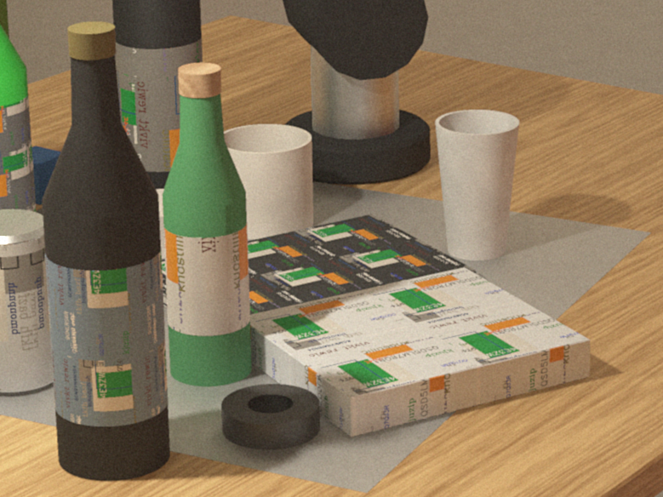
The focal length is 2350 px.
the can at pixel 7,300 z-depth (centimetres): 167
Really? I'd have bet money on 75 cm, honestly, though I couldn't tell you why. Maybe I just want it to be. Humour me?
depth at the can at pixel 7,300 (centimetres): 167
